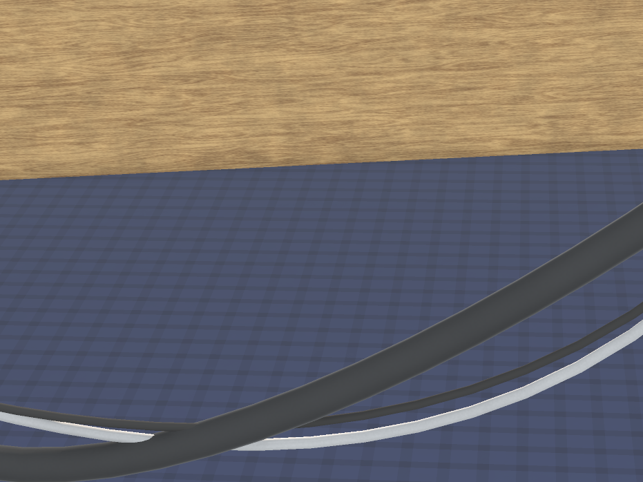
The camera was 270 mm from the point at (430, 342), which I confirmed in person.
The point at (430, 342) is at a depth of 270 mm.
